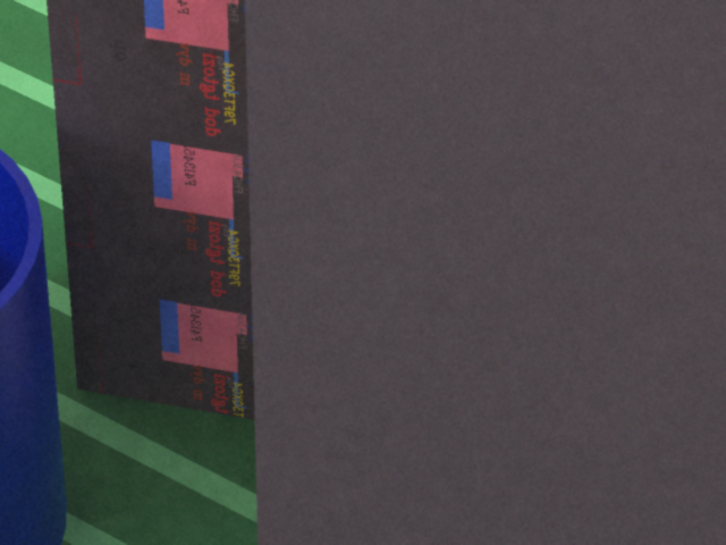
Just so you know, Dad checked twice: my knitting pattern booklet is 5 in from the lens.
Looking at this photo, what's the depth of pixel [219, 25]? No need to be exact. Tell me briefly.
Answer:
The depth of pixel [219, 25] is 29 in.
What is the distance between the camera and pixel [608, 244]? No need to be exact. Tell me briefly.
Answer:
In camera coordinates, pixel [608, 244] has a depth of 20 in.
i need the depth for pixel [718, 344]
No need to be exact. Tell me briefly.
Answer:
Pixel [718, 344] sits 19 in from the camera.
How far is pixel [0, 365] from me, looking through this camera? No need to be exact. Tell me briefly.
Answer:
The range from the camera to pixel [0, 365] is 29 in.
